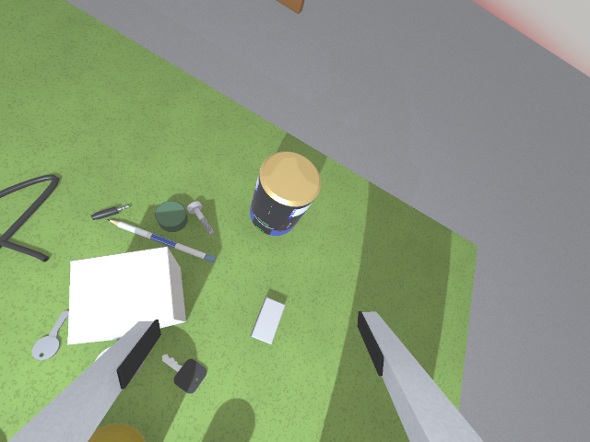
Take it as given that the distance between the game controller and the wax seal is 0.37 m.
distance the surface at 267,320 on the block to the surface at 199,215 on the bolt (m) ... 0.17
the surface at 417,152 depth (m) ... 1.79
